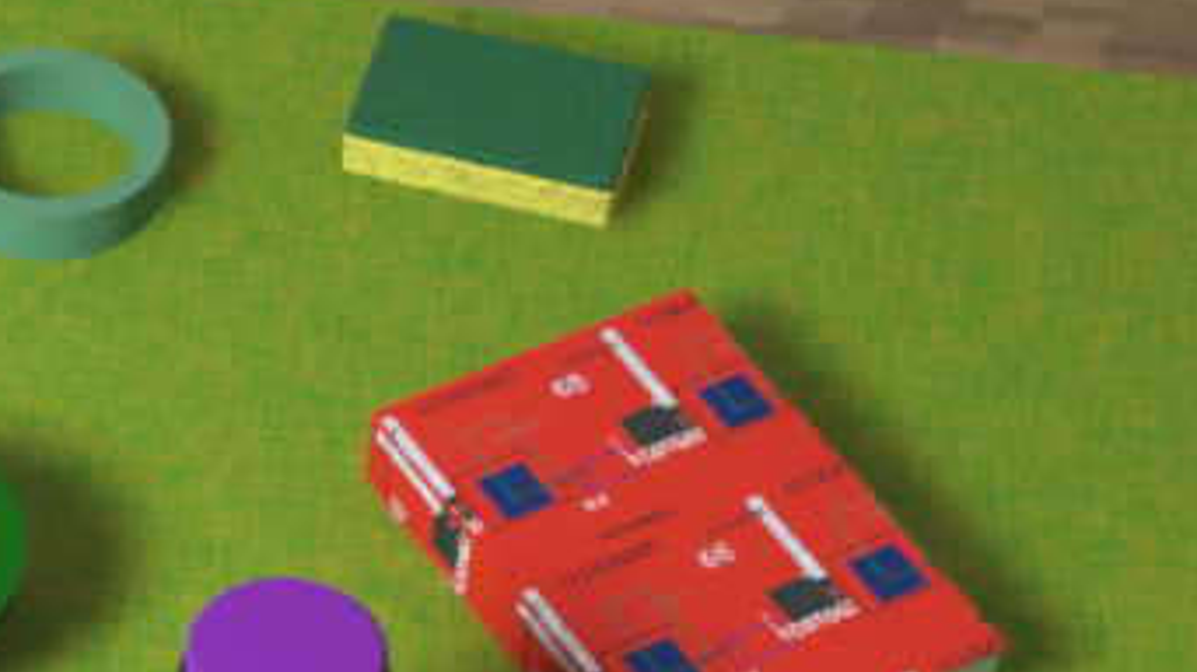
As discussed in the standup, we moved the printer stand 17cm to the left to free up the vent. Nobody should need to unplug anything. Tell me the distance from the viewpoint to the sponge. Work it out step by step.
Physical size ≈ 10.9 cm
Edge pixels: (361, 90), (631, 149)
Apparent size = sqrt((631 - 361)^2 + (149 - 90)^2) = 276 px
Focal length ≈ 5550 px
Depth = focal length * physical size / apparent size = 5550 * 10.9 / 276 = 219.2 cm
